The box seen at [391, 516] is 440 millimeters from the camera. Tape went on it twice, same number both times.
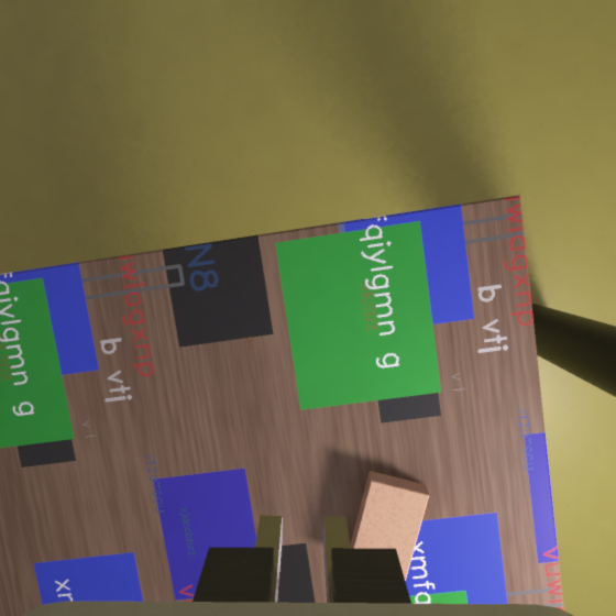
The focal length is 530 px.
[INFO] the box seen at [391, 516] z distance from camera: 440 millimeters.
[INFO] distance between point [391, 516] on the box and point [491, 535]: 94 millimeters.
